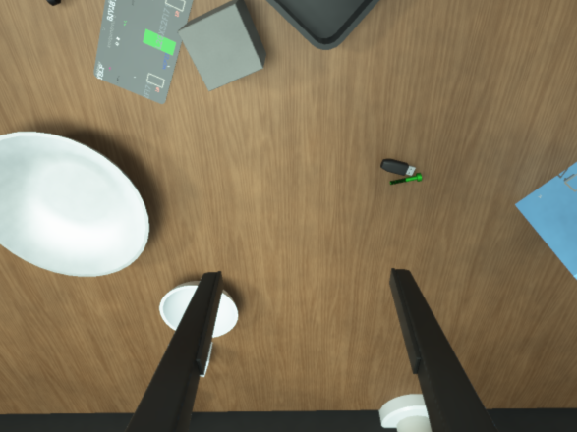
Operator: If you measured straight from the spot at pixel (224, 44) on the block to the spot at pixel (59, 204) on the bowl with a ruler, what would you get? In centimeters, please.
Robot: 22.4cm
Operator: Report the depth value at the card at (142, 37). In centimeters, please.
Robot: 28.8cm
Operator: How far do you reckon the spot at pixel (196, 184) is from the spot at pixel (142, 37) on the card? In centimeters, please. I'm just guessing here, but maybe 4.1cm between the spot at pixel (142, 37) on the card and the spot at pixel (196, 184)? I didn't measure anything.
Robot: 12.2cm
